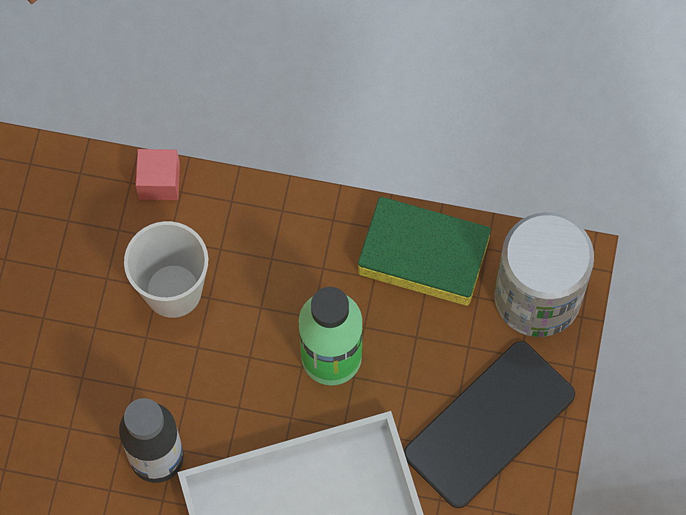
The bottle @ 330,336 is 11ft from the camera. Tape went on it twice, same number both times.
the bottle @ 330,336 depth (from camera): 11ft
